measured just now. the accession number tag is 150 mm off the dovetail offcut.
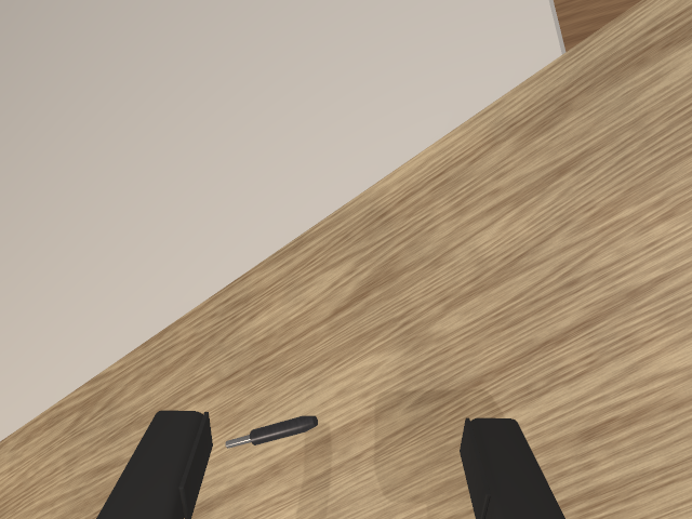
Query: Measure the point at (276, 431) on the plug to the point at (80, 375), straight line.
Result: It comes to 155 mm.
